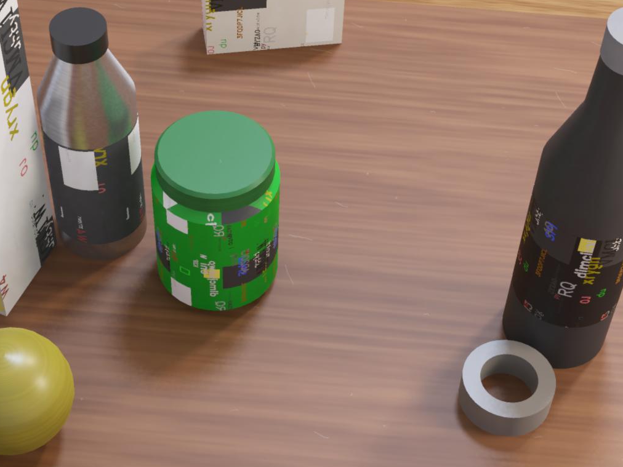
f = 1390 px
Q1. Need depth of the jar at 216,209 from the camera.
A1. I'd say 736 millimetres.

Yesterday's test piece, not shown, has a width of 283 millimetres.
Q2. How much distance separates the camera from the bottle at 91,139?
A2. Roughly 749 millimetres.

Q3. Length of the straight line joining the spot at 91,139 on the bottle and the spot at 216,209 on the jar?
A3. roughly 79 millimetres

